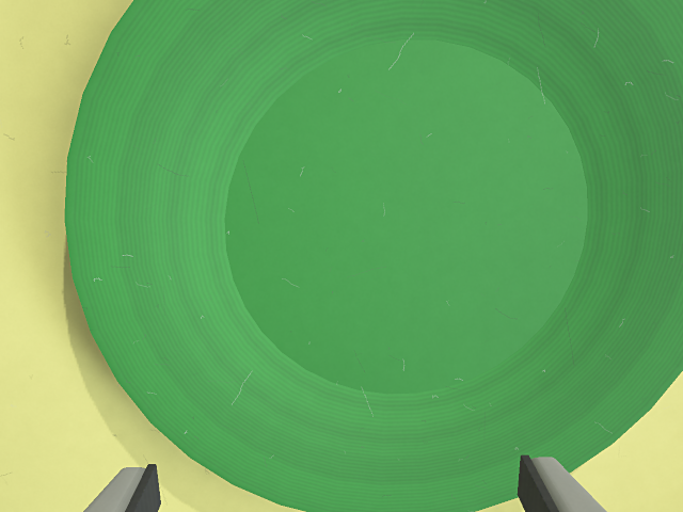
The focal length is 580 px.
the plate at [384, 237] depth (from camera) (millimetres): 246
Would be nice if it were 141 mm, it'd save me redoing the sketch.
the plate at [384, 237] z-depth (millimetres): 246
